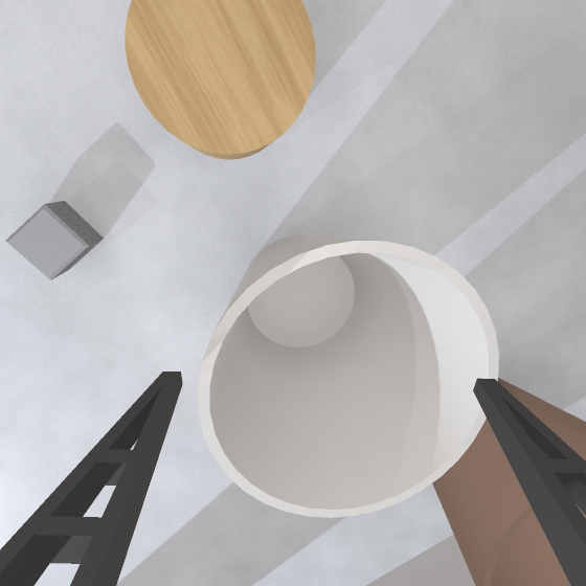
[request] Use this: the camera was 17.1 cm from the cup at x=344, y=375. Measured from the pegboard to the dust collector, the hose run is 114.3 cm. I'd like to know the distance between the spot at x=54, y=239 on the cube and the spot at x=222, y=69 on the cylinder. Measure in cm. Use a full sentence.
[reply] The Euclidean distance from the spot at x=54, y=239 on the cube to the spot at x=222, y=69 on the cylinder measures 9 cm.
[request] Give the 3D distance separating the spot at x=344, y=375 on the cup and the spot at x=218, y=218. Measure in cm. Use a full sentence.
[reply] A string stretched from the spot at x=344, y=375 on the cup to the spot at x=218, y=218 would measure 8.9 cm.
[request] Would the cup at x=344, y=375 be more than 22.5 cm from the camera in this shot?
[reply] No
